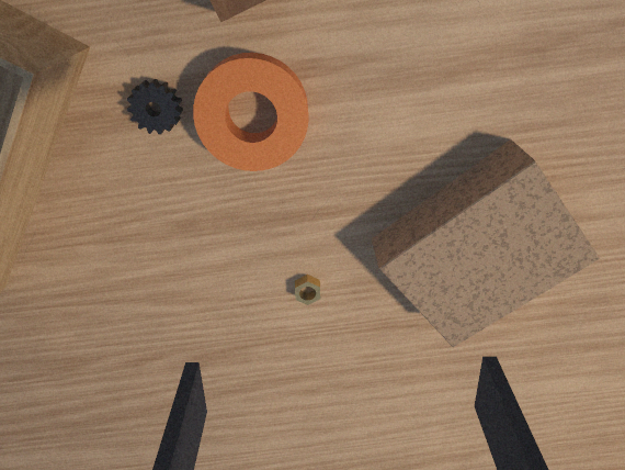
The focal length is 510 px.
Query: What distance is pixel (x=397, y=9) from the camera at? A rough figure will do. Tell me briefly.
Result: The camera is 30 centimeters from pixel (x=397, y=9).
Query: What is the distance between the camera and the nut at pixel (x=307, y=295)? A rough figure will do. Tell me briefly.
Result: Approximately 40 centimeters.
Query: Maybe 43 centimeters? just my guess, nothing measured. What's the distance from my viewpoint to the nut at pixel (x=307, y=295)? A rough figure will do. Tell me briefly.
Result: Around 40 centimeters.
